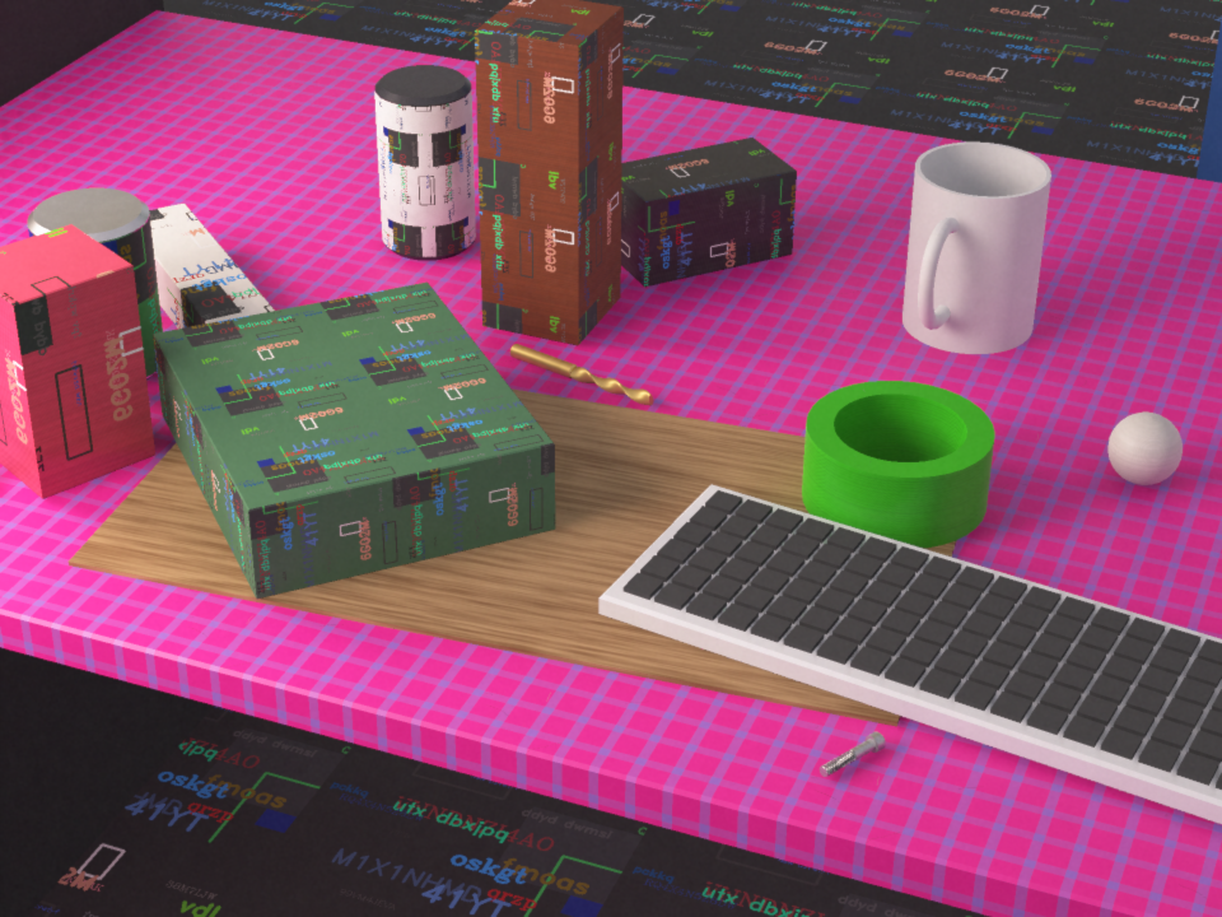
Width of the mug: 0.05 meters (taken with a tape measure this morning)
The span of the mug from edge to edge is 0.05 meters.
